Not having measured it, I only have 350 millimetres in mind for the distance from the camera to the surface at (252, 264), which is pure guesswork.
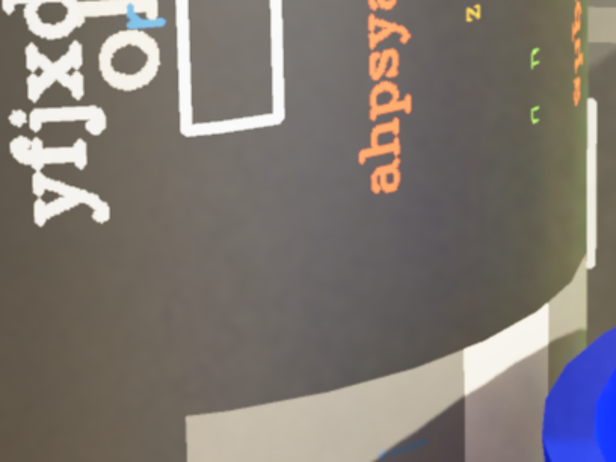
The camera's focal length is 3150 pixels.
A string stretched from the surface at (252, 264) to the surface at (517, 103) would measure 22 millimetres.
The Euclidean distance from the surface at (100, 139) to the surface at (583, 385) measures 33 millimetres.
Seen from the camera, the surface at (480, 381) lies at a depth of 199 millimetres.
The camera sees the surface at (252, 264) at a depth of 186 millimetres.
